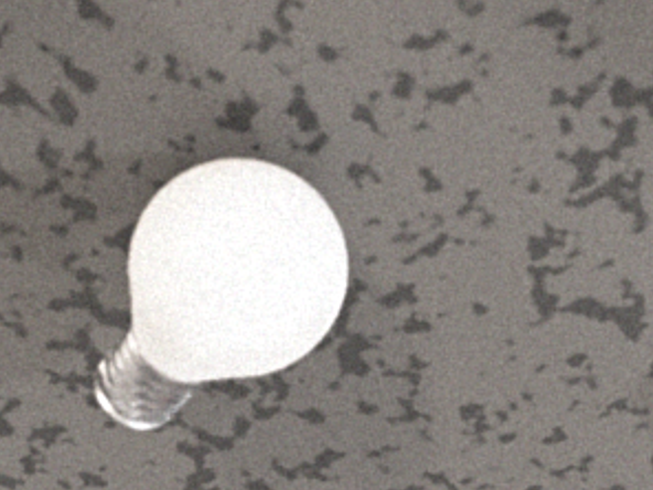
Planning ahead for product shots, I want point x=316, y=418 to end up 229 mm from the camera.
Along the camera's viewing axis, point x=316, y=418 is 182 mm out.
